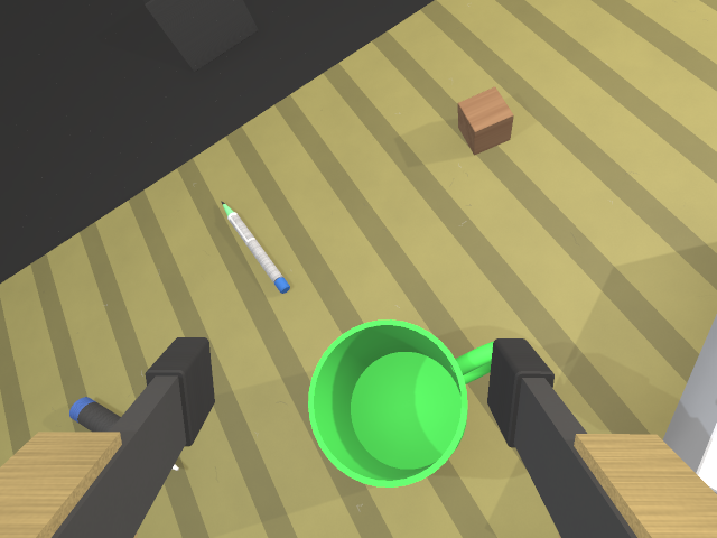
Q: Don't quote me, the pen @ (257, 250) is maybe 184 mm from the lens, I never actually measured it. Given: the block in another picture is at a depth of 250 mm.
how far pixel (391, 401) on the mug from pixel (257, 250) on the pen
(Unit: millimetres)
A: Straight line: 164 mm.
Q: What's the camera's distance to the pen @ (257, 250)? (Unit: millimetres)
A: The depth is 373 mm.
